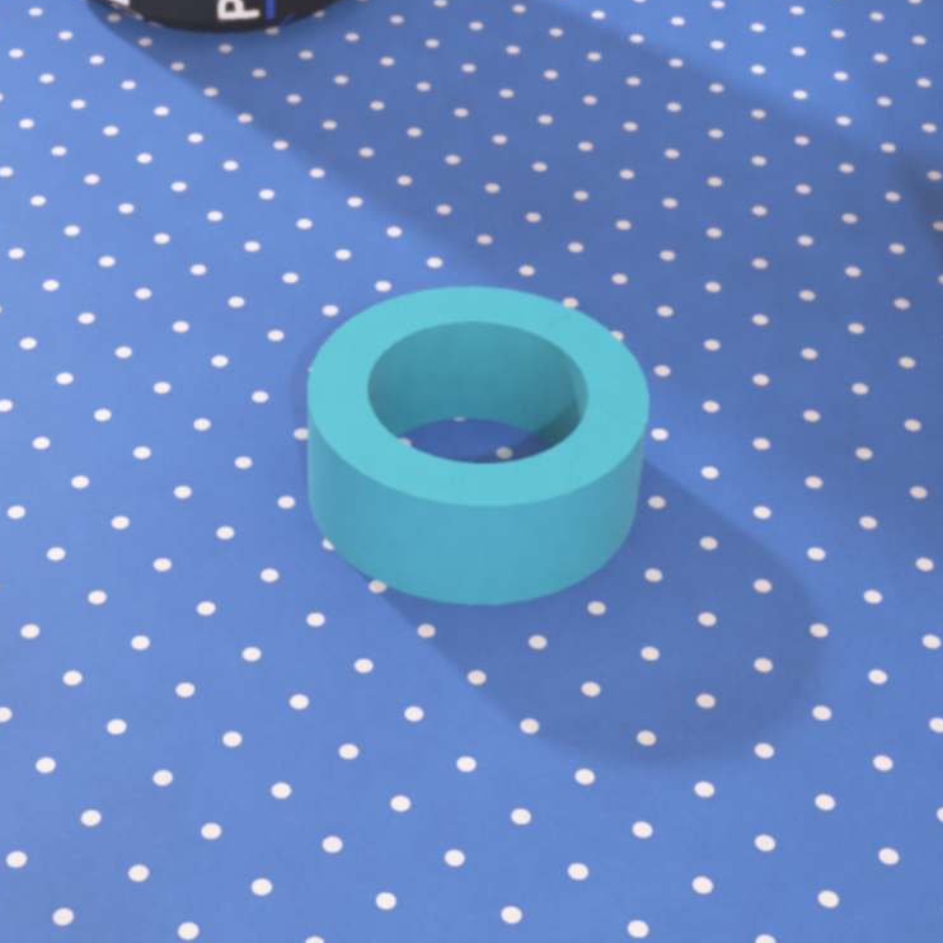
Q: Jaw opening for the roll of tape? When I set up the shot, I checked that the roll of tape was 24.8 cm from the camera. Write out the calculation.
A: Distance = 24.8 cm (from the question)
Edge pixels: (308, 446), (643, 446)
Apparent size = 643 − 308 = 335 px
Focal length ≈ 2230 px
Actual size = distance × apparent size / focal length = 24.8 × 335 / 2230 = 3.7 cm
